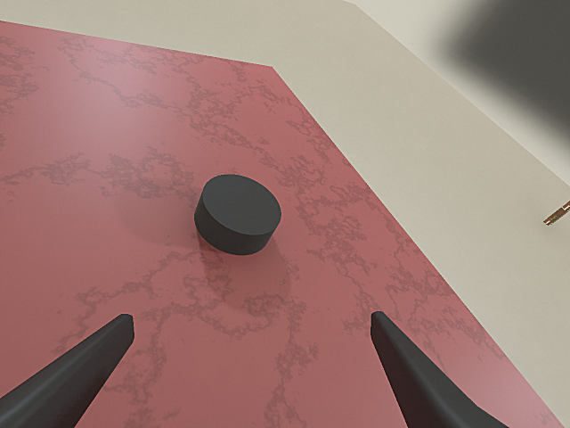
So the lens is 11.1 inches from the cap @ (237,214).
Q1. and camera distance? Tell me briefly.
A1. Using the given value, 11.1 inches.

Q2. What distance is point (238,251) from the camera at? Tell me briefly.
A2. Depth: 11.2 inches.

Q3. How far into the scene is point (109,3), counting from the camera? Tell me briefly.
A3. The depth is 113.6 inches.

